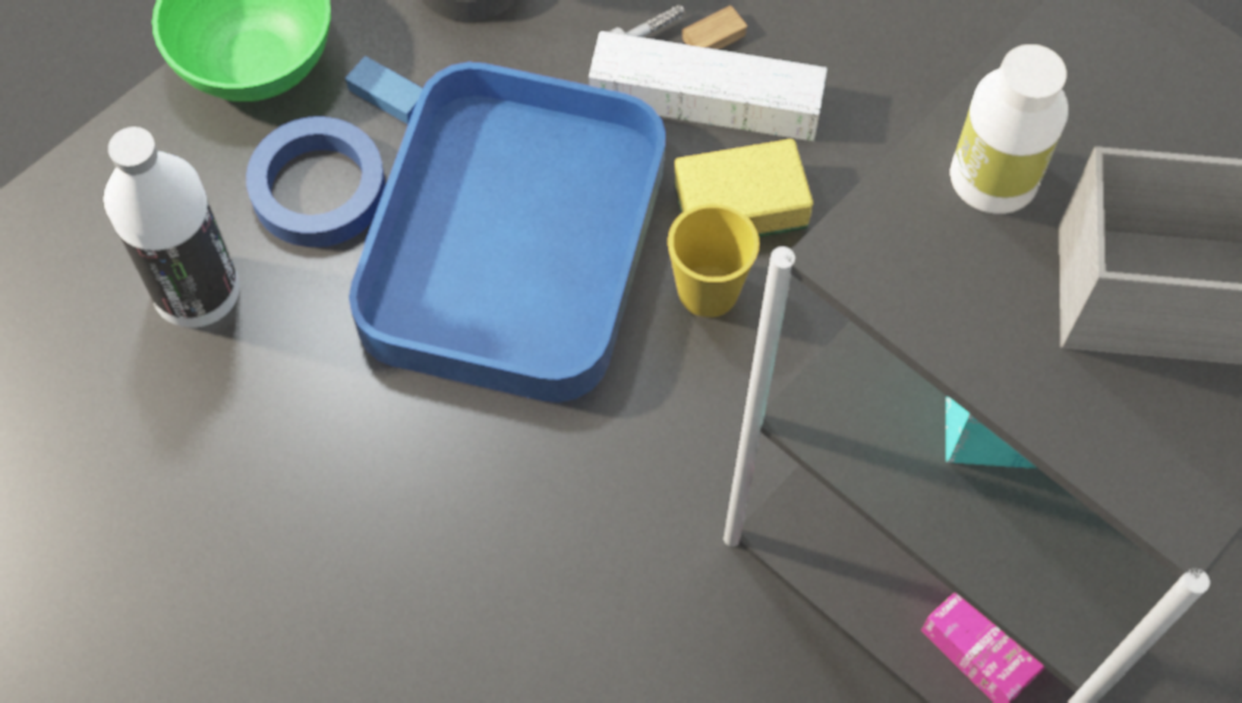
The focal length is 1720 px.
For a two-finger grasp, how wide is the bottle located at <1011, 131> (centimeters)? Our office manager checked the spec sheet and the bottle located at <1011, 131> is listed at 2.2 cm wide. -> 2.2 cm wide.
